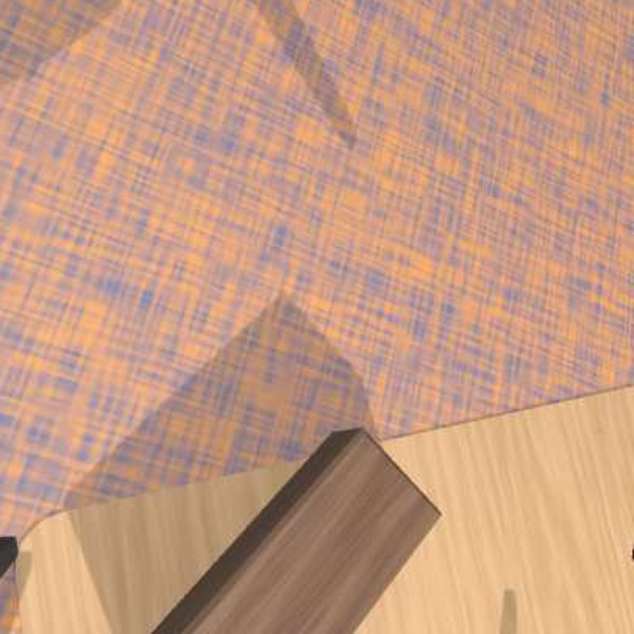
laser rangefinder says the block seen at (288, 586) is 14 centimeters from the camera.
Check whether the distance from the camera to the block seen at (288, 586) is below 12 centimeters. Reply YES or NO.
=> NO.
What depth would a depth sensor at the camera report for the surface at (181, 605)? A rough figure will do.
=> 15 centimeters.
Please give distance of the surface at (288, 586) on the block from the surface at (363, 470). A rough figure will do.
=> 3 centimeters.
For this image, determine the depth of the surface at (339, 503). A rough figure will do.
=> 15 centimeters.
